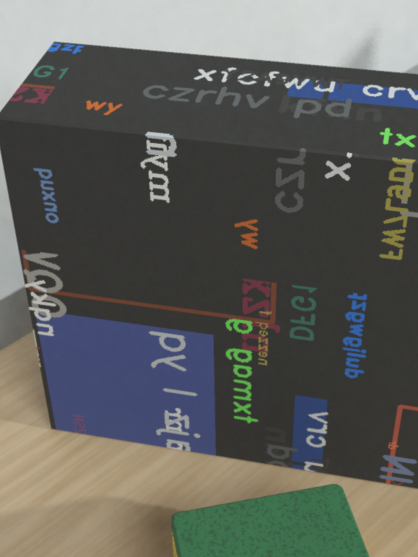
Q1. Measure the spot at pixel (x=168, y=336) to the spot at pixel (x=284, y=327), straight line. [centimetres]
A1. ~4.8 cm

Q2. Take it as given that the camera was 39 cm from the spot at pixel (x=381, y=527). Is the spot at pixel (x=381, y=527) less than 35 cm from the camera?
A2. Nope

